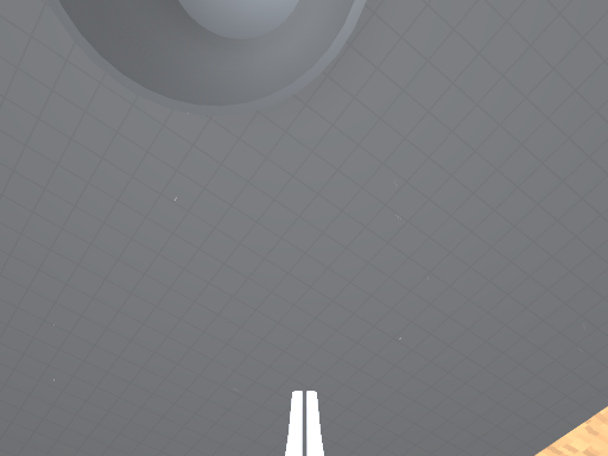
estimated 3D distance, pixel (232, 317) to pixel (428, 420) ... 16 centimeters.
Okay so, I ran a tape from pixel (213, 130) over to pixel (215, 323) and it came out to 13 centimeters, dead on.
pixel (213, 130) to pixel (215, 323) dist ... 13 centimeters.
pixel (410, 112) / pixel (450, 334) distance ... 16 centimeters.
